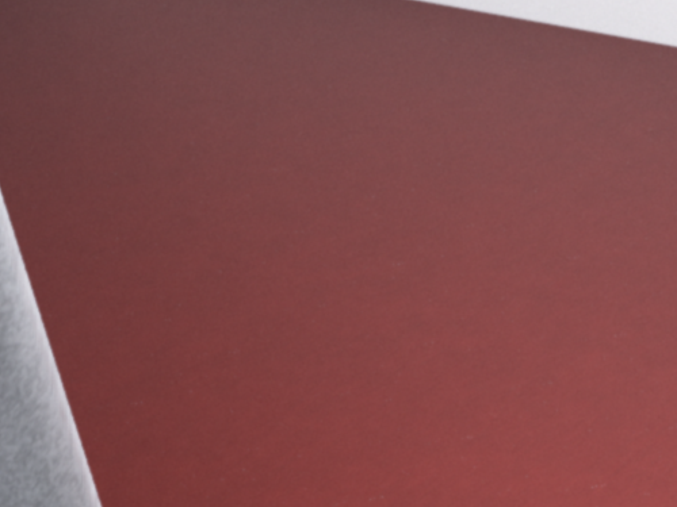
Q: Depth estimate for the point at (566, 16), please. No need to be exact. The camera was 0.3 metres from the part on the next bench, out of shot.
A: 3.9 metres
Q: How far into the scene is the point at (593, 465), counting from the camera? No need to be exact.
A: 2.4 metres
